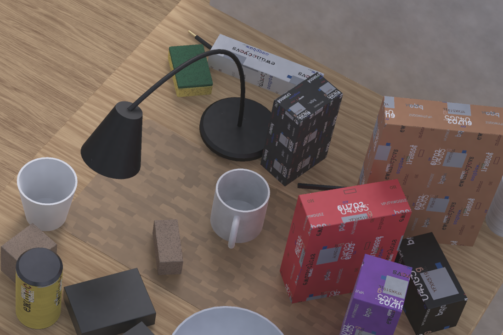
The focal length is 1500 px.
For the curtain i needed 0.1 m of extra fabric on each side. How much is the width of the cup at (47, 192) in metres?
0.1 m

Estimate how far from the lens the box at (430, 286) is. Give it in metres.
2.2 m

